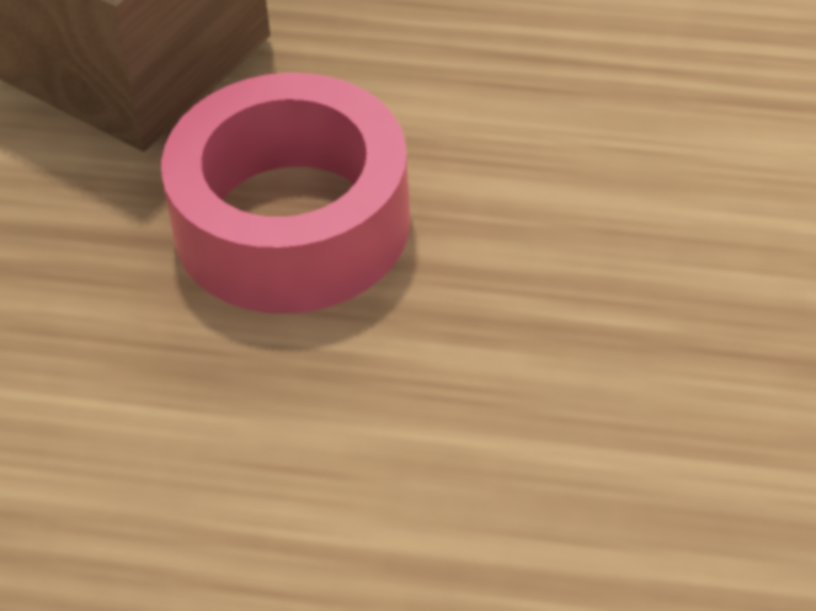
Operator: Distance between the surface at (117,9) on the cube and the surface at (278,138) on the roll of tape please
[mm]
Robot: 43 mm
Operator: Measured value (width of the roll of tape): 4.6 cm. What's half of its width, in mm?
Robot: 23 mm
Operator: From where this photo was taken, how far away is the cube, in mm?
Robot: 402 mm
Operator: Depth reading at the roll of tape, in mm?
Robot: 423 mm
